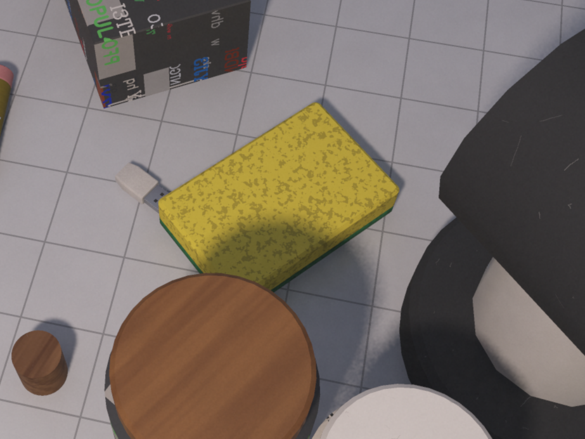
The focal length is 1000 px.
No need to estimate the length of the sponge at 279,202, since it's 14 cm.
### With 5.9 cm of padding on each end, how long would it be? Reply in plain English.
It works out to 25.8 cm.

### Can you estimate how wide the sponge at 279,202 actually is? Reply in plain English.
9.3 cm

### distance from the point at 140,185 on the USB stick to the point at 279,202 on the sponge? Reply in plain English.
Straight line: 9.9 cm.

